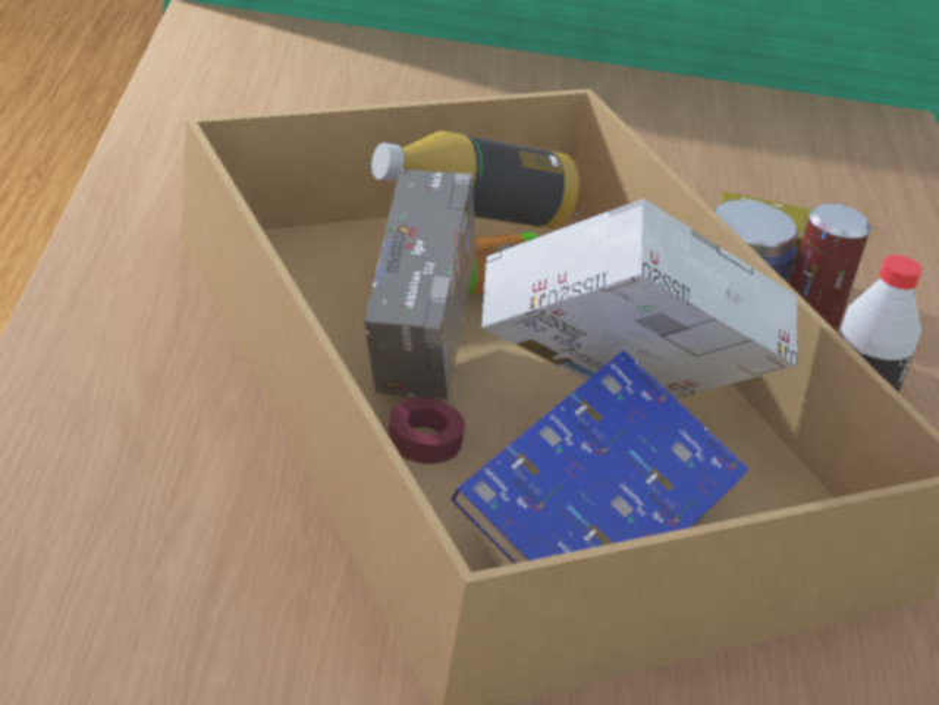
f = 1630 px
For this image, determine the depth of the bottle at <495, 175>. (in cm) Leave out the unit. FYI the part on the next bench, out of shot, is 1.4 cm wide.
137.5
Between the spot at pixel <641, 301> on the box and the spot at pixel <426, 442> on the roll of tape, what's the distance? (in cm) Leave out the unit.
20.3
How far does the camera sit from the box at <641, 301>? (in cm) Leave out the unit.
116.9
